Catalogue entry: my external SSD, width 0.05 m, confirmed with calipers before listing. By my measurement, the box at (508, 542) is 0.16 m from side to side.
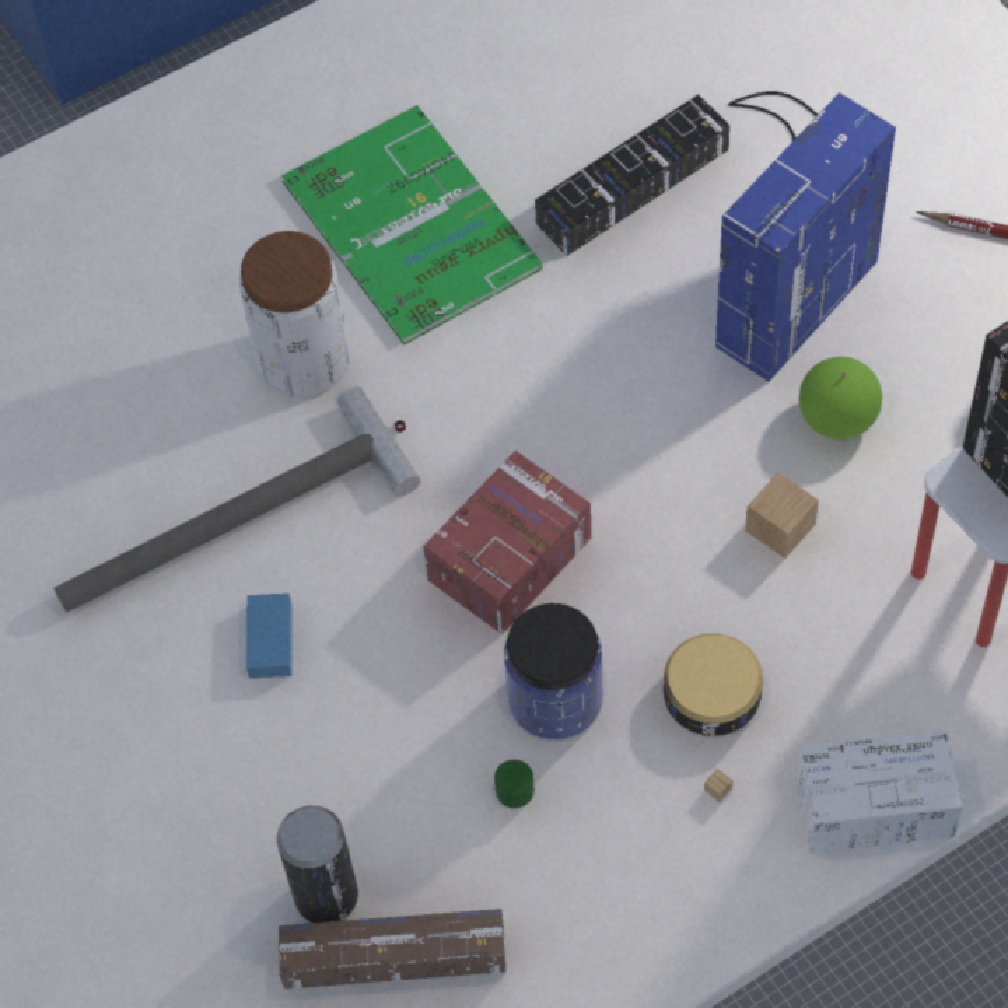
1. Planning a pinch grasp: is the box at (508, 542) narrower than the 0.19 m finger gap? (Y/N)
Y
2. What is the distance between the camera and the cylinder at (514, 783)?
Relative to the camera, the cylinder at (514, 783) sits at a depth of 2.6 m.
